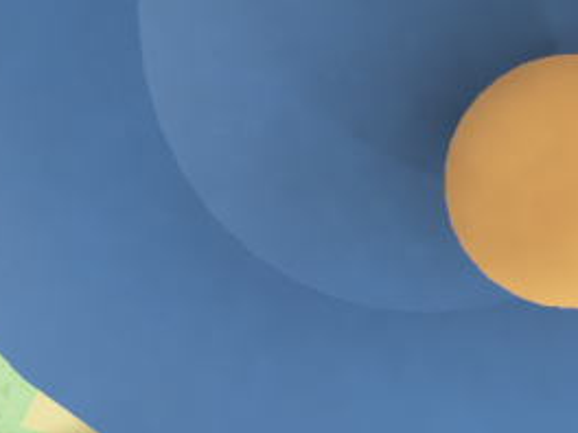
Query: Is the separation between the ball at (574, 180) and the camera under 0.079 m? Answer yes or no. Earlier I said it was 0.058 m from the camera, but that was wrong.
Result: No.
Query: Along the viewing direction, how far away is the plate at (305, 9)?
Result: 0.151 m.
